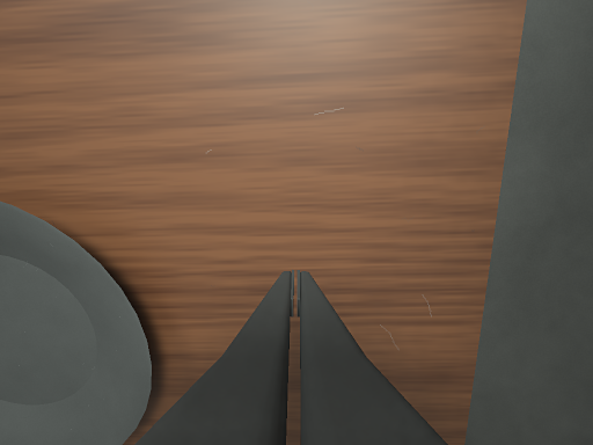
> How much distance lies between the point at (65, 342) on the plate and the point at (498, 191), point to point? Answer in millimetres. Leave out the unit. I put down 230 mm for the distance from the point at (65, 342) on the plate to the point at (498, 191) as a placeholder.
271
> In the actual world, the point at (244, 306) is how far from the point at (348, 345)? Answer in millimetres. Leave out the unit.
144
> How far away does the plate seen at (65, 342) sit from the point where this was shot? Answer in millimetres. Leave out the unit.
224
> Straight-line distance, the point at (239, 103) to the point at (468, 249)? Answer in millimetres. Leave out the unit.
147
